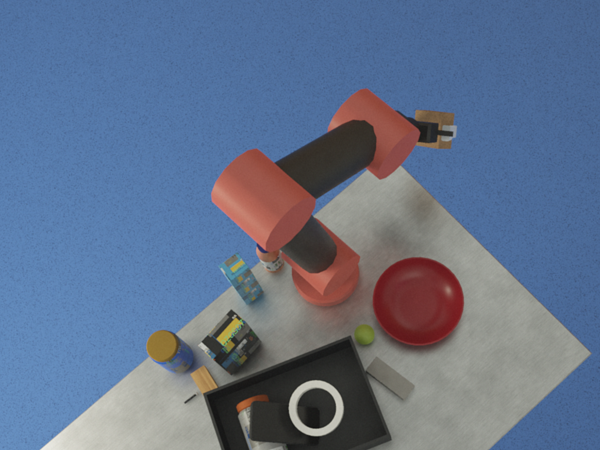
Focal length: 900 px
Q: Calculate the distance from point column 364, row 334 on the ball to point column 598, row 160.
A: about 1.23 m
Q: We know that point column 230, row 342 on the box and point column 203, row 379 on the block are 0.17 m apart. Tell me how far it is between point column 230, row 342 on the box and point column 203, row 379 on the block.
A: 0.17 m
